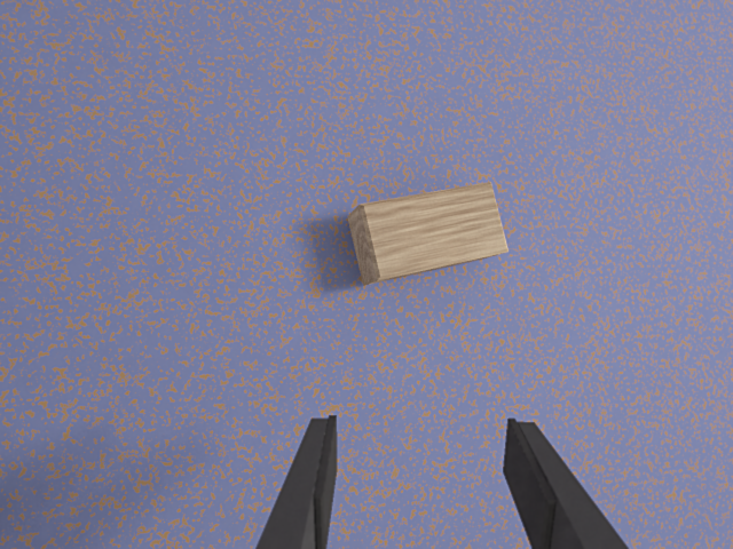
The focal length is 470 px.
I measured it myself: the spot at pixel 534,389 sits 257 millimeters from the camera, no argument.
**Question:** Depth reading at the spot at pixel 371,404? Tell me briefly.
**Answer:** The camera is separated from the spot at pixel 371,404 by 233 millimeters.

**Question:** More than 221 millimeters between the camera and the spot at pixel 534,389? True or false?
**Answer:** True.

